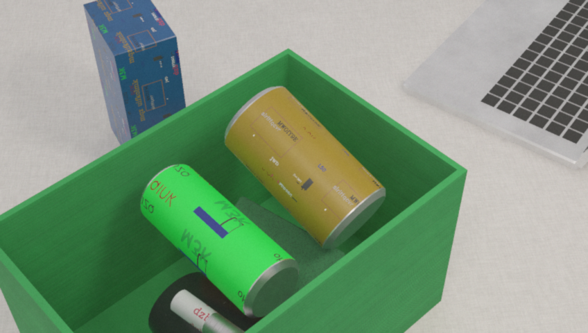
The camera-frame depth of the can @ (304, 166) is 629 millimeters.
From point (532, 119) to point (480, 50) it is 123 millimeters.
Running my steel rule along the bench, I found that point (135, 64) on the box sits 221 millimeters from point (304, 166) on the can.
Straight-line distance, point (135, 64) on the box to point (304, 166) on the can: 221 millimeters.
